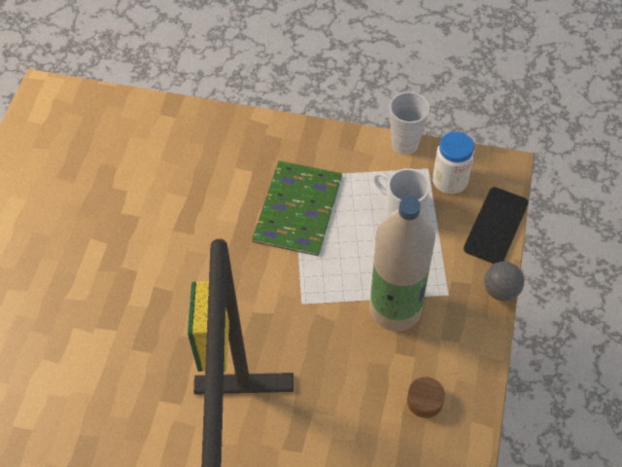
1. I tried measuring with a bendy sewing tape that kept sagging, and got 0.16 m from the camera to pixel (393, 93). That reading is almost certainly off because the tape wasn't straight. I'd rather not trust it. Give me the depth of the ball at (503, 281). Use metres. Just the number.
1.54
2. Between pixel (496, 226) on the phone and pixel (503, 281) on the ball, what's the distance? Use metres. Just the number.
0.15
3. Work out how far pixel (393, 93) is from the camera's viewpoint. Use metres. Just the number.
3.02
